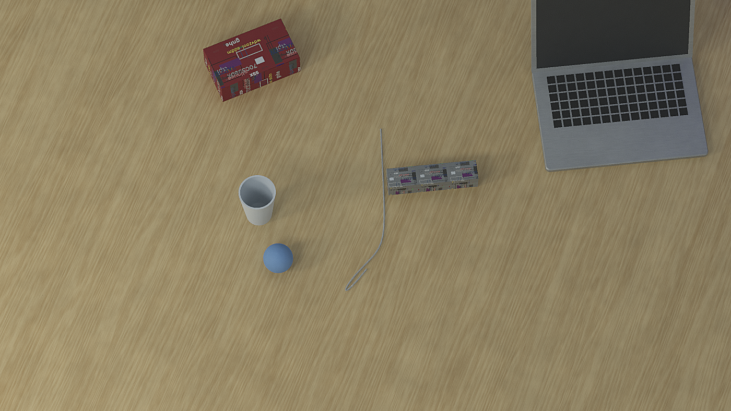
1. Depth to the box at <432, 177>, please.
Estimated at 5.16 meters.
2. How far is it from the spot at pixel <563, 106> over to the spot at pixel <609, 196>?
roughly 0.2 meters
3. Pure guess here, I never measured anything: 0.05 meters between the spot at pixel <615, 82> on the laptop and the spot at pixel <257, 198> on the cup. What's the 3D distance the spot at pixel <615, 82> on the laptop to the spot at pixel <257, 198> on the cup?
roughly 0.74 meters
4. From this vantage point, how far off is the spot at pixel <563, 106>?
5.24 meters or so.
